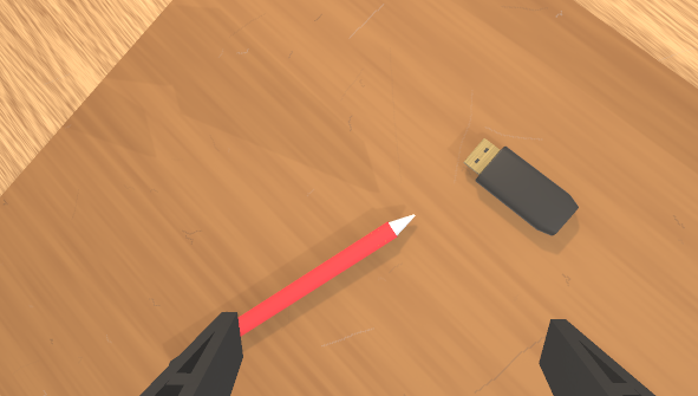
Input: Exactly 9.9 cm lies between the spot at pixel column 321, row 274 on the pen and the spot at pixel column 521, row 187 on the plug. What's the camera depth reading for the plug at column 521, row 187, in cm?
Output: Roughly 17 cm.
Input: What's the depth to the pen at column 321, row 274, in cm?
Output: Roughly 18.4 cm.
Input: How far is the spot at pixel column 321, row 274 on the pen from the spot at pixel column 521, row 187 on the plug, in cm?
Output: 9.9 cm.
